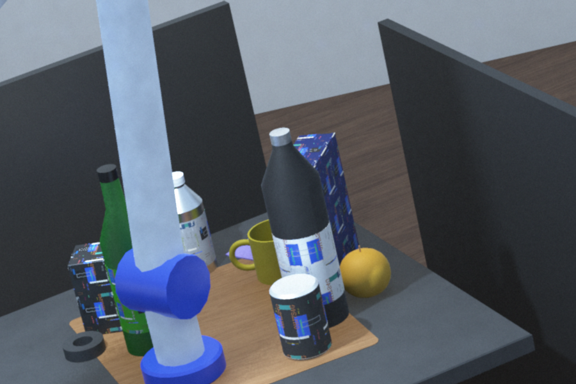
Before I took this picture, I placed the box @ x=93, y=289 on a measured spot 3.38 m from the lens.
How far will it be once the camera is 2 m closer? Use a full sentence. That comes to 1.38 m.
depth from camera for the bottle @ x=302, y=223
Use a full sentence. The bottle @ x=302, y=223 sits 3.21 m from the camera.
